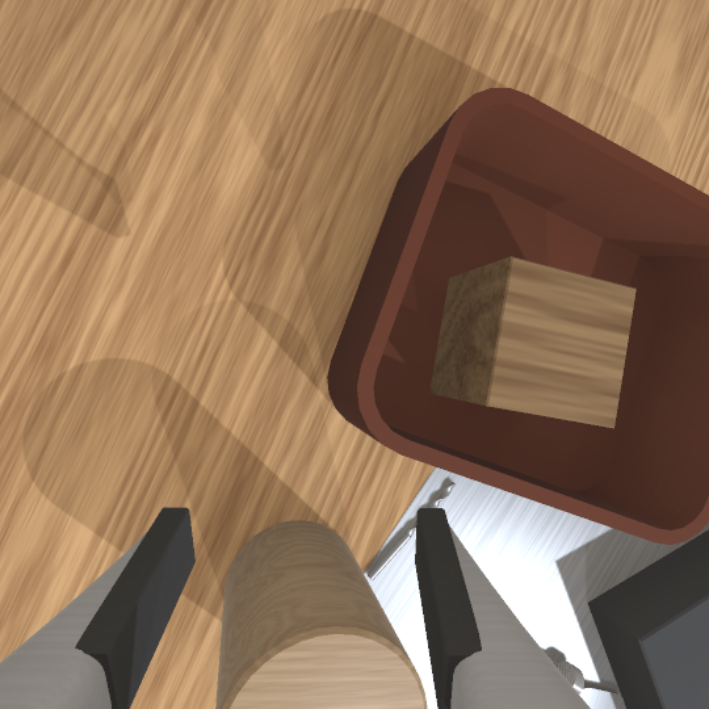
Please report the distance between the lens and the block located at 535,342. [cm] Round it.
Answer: 15 centimeters
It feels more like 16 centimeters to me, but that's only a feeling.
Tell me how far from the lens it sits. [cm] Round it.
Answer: 15 centimeters
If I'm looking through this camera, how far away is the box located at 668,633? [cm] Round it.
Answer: 18 centimeters
